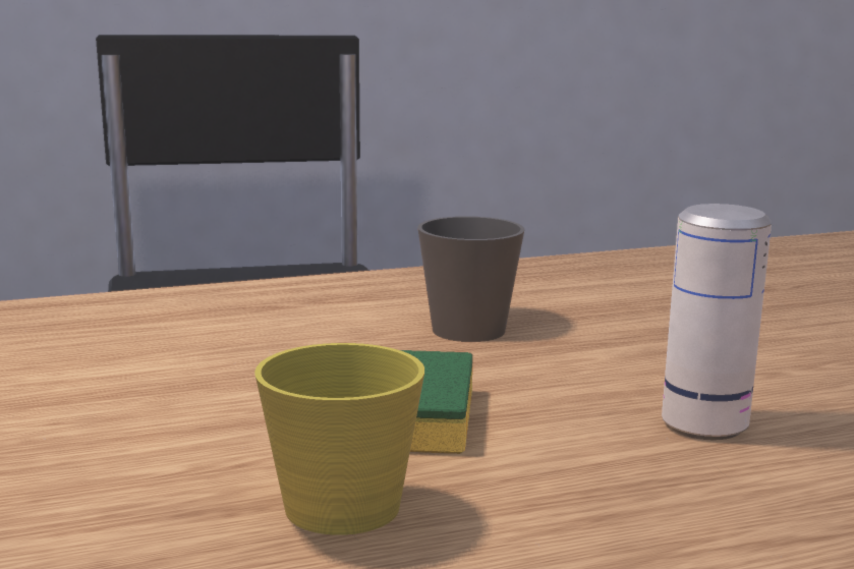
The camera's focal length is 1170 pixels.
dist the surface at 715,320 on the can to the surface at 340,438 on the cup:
24.4 cm.
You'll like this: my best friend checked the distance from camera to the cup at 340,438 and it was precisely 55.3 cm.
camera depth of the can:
67.5 cm.
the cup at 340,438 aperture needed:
6.9 cm.
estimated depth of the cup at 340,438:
55.3 cm.
